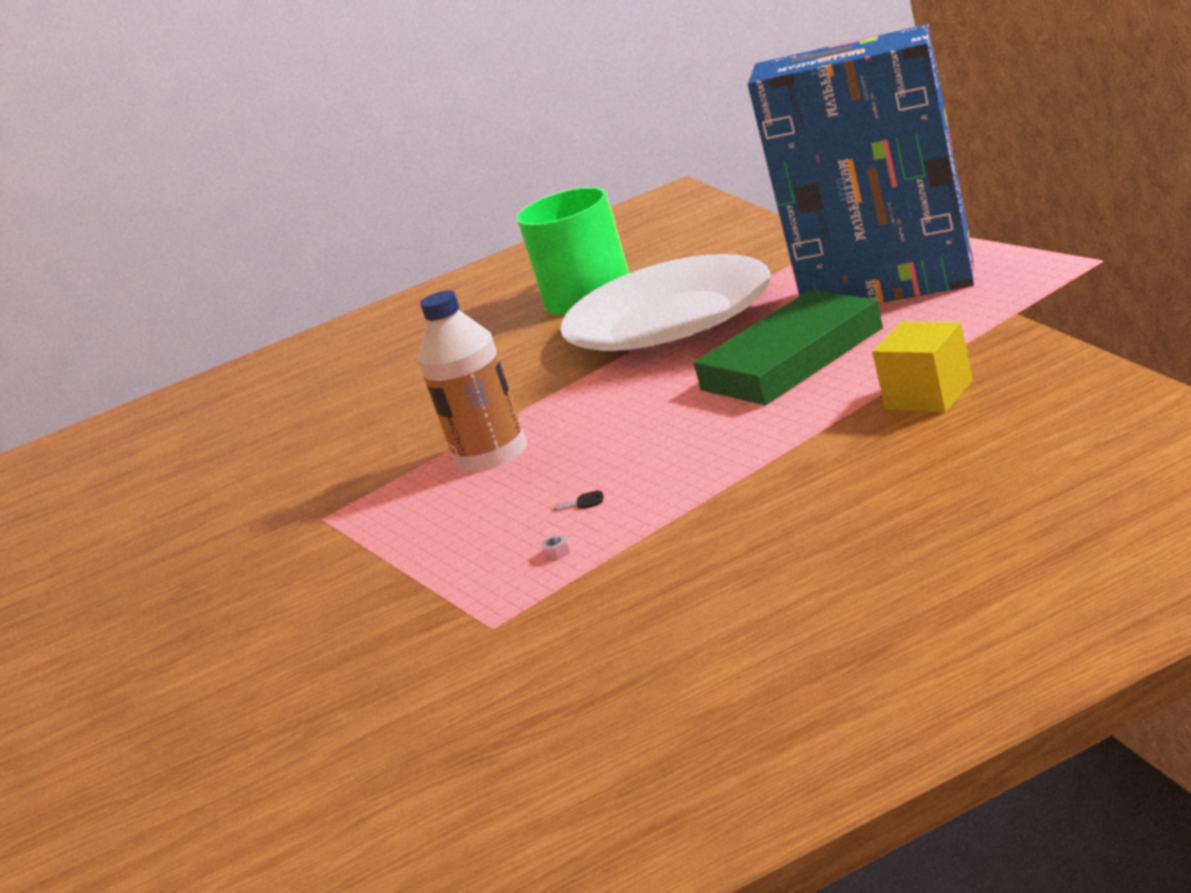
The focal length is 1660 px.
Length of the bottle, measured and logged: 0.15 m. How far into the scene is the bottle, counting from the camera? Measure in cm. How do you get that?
Physical size ~ 15.0 cm (as stated)
Endpoints: (435, 292), (494, 466)
Size in pixels = sqrt((494 - 435)**2 + (466 - 292)**2) = 184 px
Depth = focal length * physical size / size in pixels = 1660 * 15.0 / 184 = 135.3 cm
